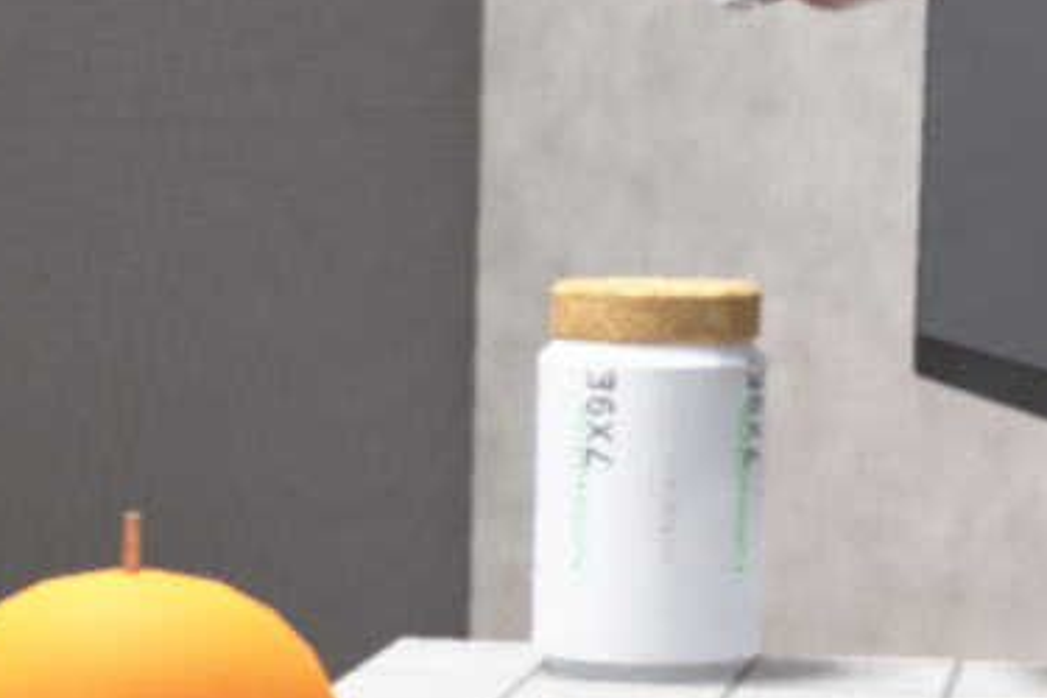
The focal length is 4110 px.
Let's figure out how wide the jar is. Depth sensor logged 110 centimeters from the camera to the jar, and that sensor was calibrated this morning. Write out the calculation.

Distance = 110.0 cm, as given
Endpoints: (540, 478), (763, 483)
Apparent size = sqrt((763 - 540)^2 + (483 - 478)^2) = 223 px
Real size = distance * apparent size / focal length = 110.0 * 223 / 4110 = 6.0 cm
